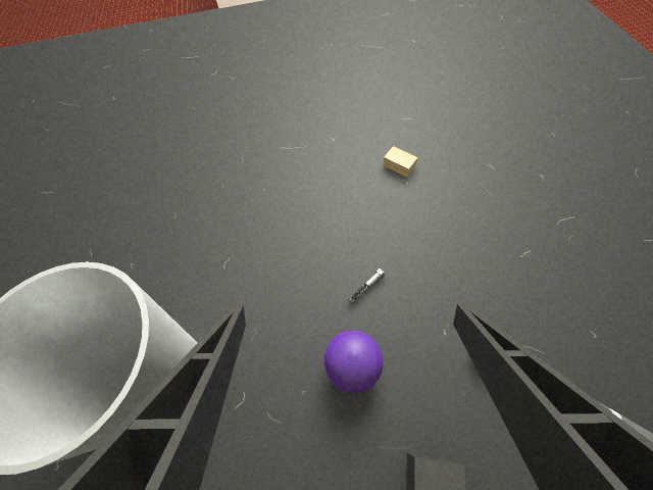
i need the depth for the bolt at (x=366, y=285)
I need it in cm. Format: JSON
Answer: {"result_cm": 25.8}
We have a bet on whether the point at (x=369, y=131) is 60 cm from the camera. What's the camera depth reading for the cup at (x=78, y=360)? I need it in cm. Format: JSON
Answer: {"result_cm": 20.2}
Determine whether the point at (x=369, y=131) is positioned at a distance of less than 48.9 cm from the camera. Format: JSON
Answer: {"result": true}
